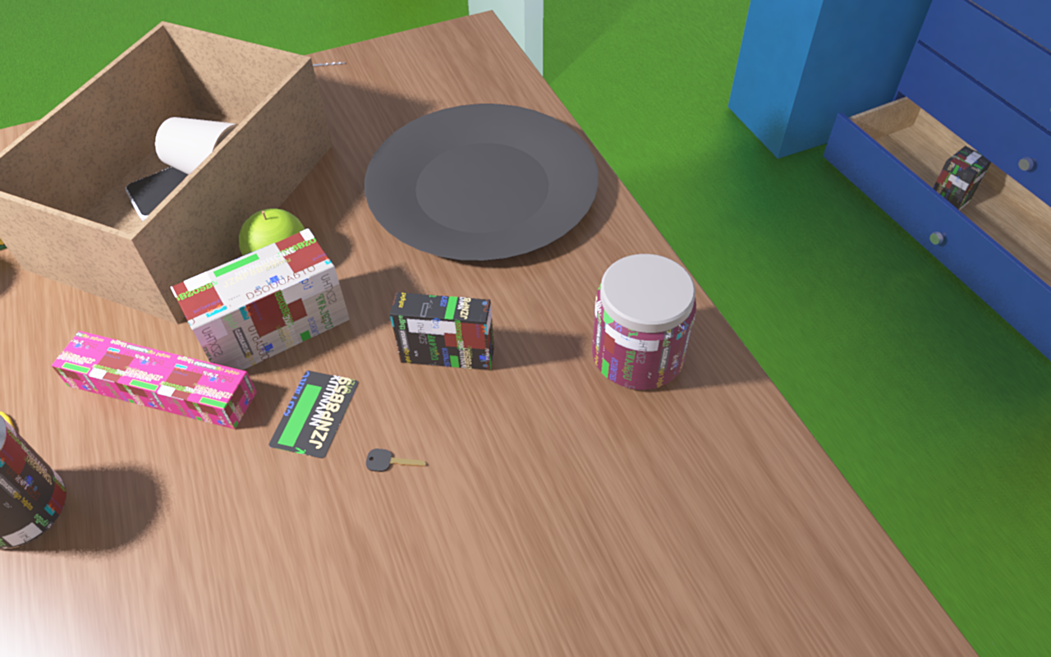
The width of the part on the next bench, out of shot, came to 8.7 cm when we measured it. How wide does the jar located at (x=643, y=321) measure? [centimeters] 8.4 centimetres
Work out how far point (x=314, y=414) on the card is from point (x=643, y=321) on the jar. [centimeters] I'd say 31.1 centimetres.
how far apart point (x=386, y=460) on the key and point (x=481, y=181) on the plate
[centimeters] 36.7 centimetres or so.
